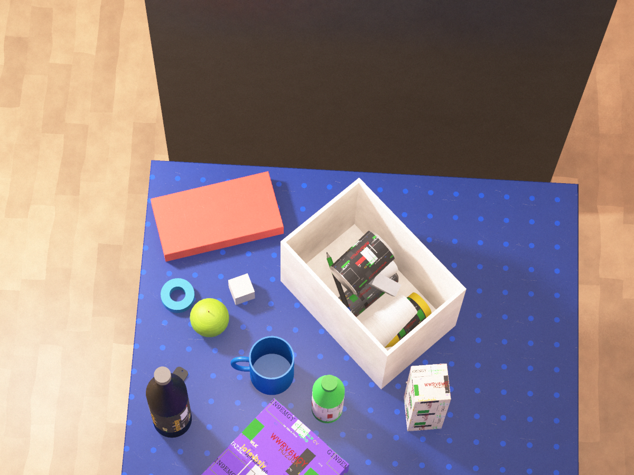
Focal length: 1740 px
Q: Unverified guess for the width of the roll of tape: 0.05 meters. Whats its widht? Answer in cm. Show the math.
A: Depth ≈ 346.3 cm
Edges: (160, 295), (194, 295)
Span in pixels = 194 − 160 = 34 px
Physical span = depth × span in pixels ÷ focal length = 346.3 × 34 ÷ 1740 = 6.8 cm
